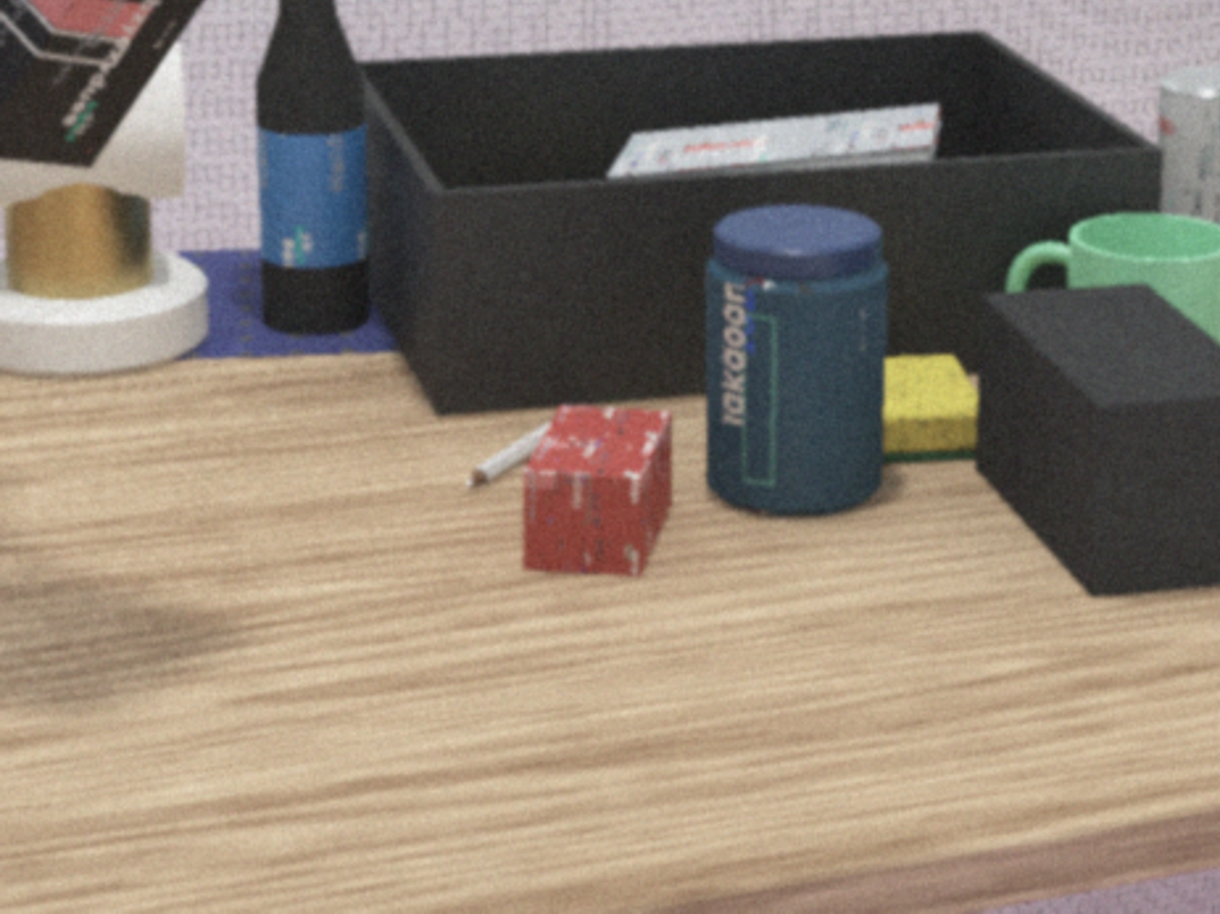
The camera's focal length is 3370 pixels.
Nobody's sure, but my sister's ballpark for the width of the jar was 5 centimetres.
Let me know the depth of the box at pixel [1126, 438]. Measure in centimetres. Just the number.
152
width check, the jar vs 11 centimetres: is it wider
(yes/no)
No.
